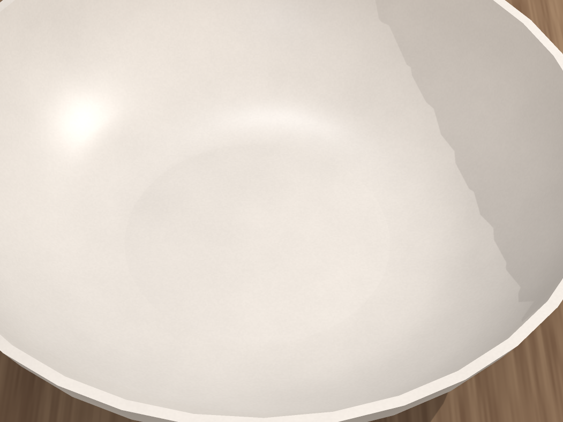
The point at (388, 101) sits 0.442 m from the camera.
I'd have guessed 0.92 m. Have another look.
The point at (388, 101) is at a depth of 0.442 m.
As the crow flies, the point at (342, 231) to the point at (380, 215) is 0.014 m.
